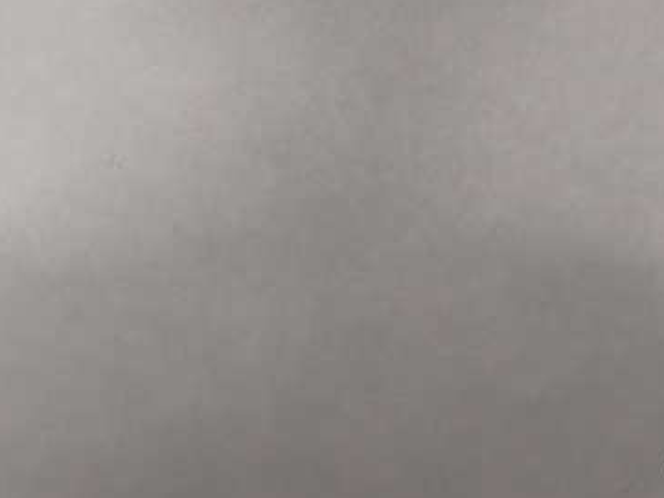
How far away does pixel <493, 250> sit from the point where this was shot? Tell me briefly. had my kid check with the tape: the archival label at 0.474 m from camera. 0.092 m, roughly.
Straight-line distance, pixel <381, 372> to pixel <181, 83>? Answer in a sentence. The distance is about 0.041 m.
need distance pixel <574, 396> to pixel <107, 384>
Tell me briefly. approx 0.056 m
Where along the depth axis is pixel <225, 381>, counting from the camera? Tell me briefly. 0.097 m, roughly.
